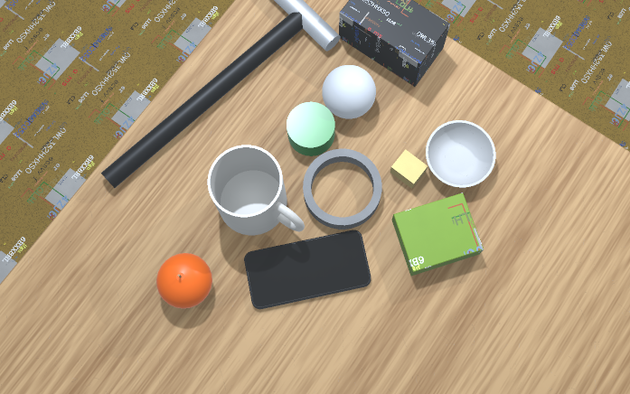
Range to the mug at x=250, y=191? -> The distance between the lens and the mug at x=250, y=191 is 107.7 cm.
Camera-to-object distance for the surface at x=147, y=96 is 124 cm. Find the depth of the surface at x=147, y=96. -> Measured from the camera, the surface at x=147, y=96 is 124 cm away.
